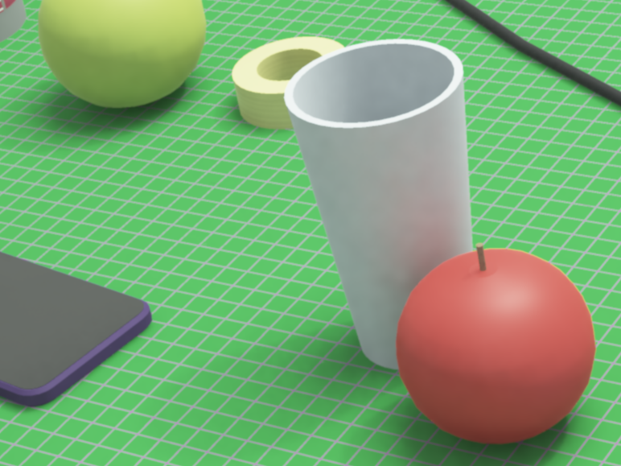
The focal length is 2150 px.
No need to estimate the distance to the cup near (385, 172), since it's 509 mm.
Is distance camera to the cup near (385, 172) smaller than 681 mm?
Yes.
